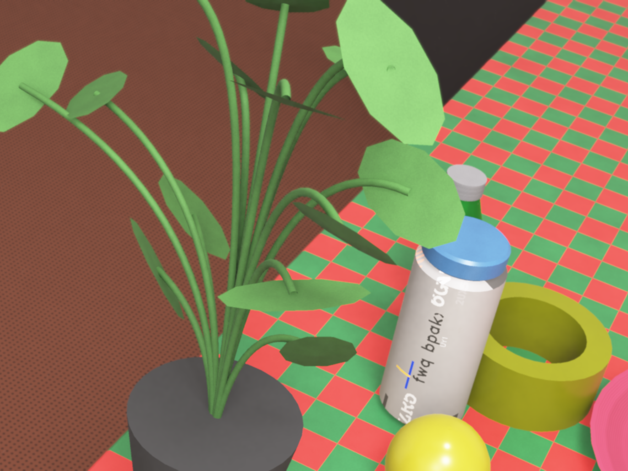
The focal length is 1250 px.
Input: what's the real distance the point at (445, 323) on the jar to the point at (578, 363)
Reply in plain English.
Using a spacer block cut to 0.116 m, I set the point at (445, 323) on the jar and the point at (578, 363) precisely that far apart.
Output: That's given as 0.116 m.
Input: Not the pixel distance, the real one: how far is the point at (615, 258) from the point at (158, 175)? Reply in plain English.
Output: I get 1.363 m.
